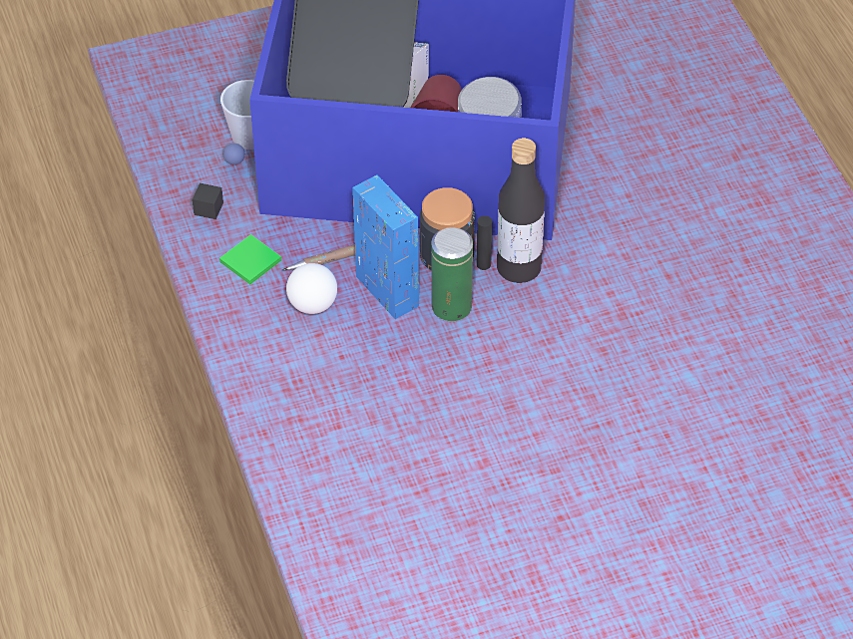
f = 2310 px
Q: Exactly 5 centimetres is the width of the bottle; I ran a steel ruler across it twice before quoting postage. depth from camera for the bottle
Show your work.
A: True size: about 5.0 cm (as stated)
Edges: (498, 210), (544, 211)
Size in pixels = sqrt((544 - 498)^2 + (211 - 210)^2) = 46 px
Distance from the camera = focal length * true size / size in pixels = 2310 * 5.0 / 46 = 251.1 cm
